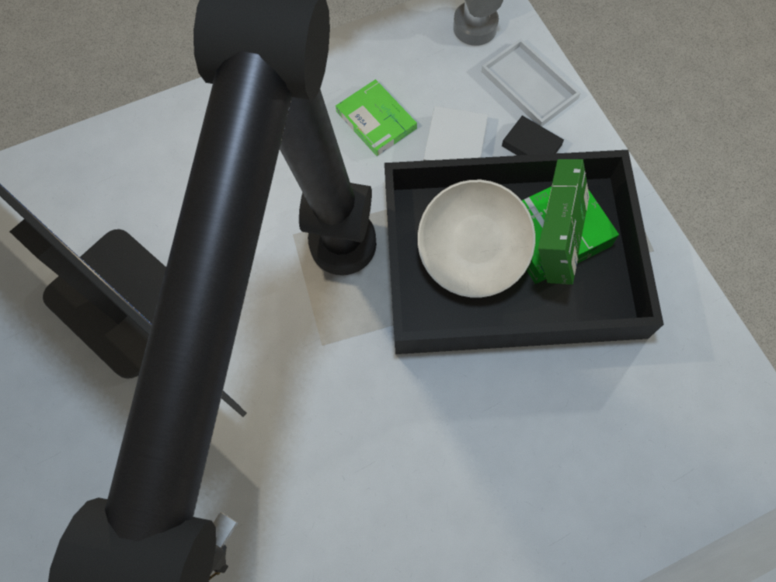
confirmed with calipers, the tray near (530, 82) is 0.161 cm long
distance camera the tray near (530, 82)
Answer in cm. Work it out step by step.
0.161 cm can't be right, so I'll go by the picture.
Actual span: about 16.1 cm
Opposite edges: (500, 53), (561, 111)
Apparent span = sqrt((561 - 500)^2 + (111 - 53)^2) = 84 px
Focal length: about 720 px
Distance = focal length * actual span / apparent span = 720 * 16.1 / 84 = 138.0 cm
